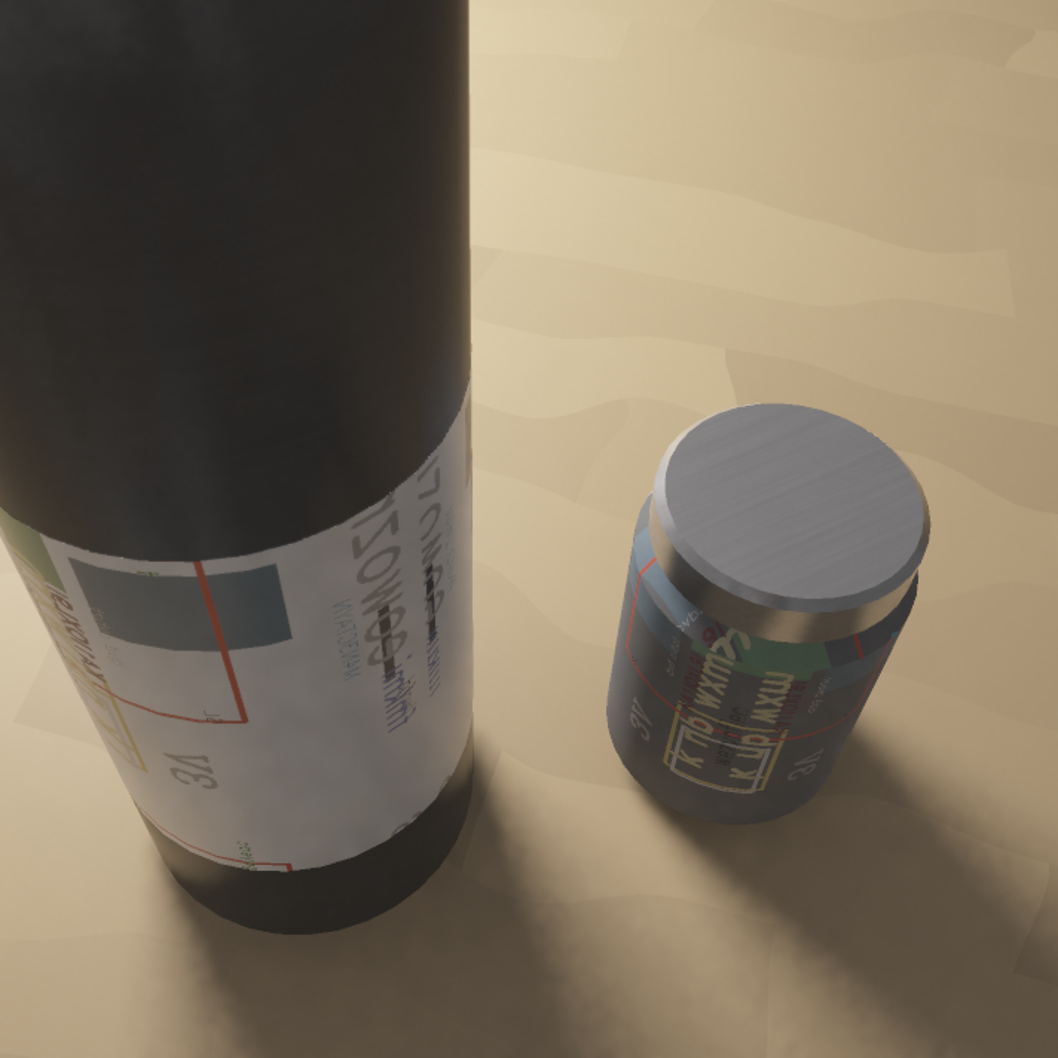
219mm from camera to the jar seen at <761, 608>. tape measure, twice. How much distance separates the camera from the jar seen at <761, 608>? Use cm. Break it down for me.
Depth ≈ 21.9 cm, as given
There's nothing to calculate: the depth is 21.9 cm.
